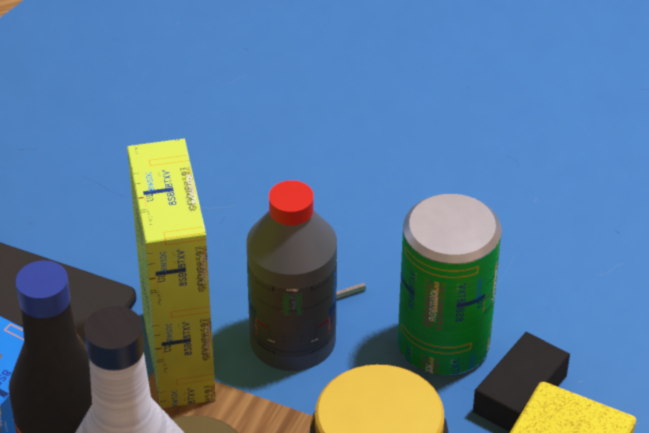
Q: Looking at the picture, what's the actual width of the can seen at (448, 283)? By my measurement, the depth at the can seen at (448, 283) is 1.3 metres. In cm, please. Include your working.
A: Depth = 130.0 cm, as given
Edge pixels: (400, 281), (495, 288)
Size in the image = sqrt((495 - 400)^2 + (288 - 281)^2) = 95 px
Focal length: about 1930 px
Physical size = depth * size in the image / focal length = 130.0 * 95 / 1930 = 6.4 cm
